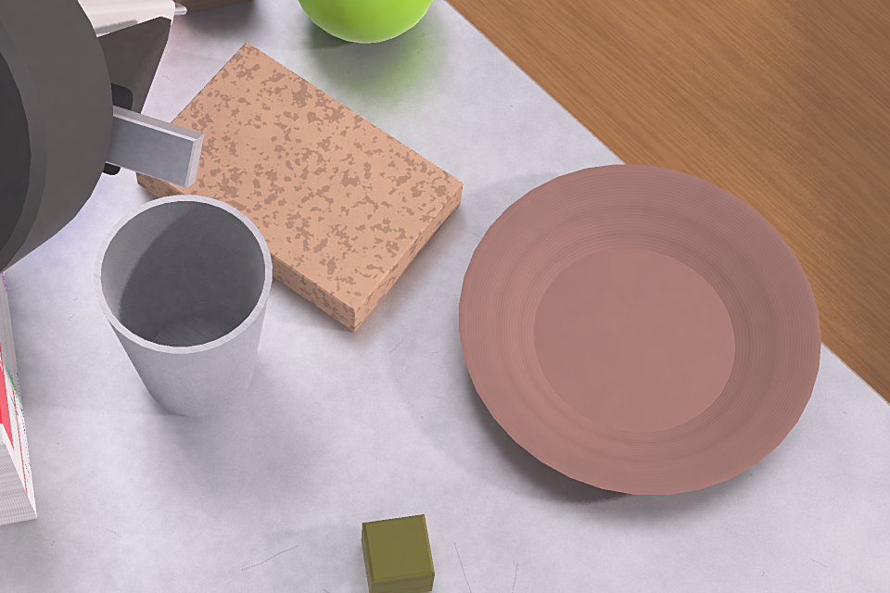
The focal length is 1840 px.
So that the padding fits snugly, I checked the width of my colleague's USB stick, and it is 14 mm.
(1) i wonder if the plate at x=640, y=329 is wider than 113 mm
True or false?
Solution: True.
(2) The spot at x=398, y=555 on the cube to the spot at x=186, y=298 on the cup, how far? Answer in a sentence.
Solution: It's about 161 mm.
